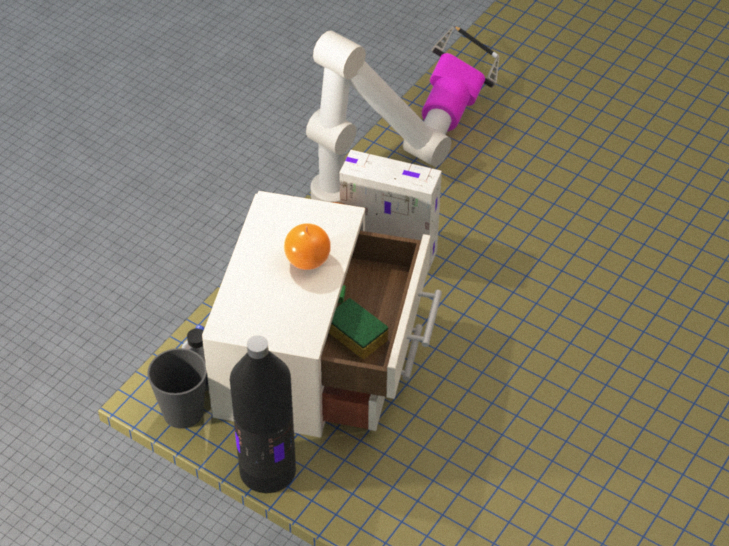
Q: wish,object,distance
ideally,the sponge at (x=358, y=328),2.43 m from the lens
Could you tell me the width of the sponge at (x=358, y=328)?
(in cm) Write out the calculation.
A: Distance from the camera ≈ 231.2 cm
Edges: (335, 312), (379, 346)
Size in the image = √((379 − 335)² + (346 − 312)²) = 56 px
Focal length ≈ 1490 px
Actual size = distance from the camera × size in the image / focal length = 231.2 × 56 / 1490 = 8.7 cm
